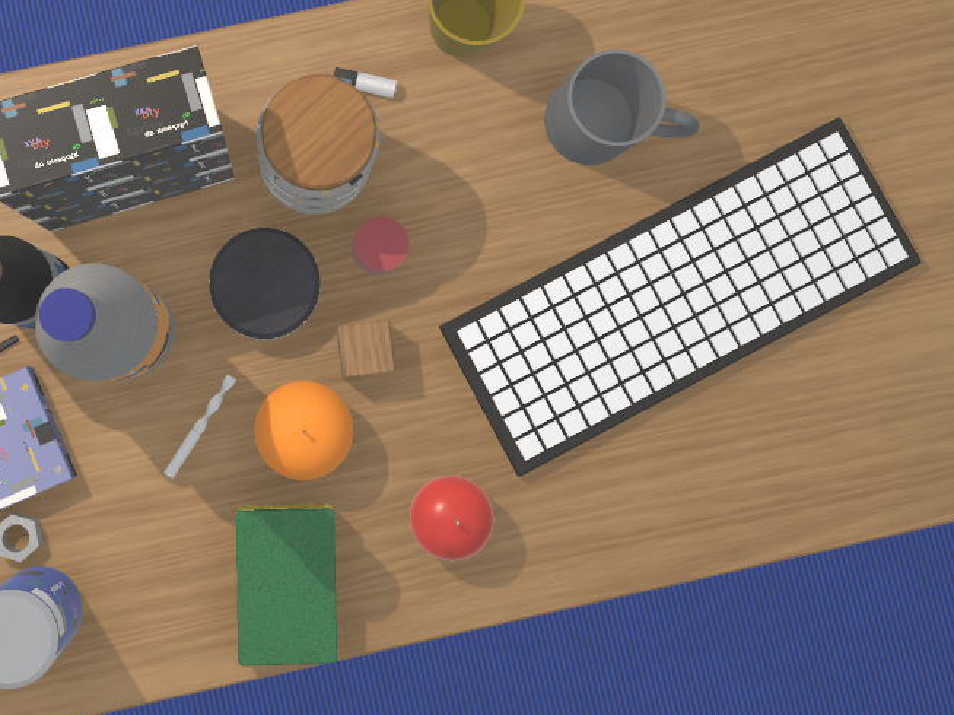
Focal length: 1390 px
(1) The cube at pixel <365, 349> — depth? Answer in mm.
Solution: Approximately 1046mm.
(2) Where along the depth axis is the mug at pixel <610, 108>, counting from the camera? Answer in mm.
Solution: Approximately 1103mm.
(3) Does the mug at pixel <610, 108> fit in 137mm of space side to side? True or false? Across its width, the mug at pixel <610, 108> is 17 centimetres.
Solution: False.
